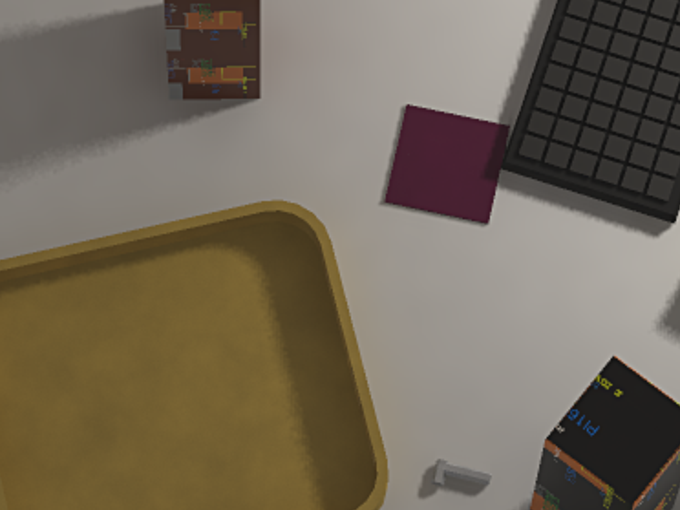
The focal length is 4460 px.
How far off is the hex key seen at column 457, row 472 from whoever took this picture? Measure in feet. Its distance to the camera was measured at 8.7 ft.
8.7
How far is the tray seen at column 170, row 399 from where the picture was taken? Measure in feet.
8.8
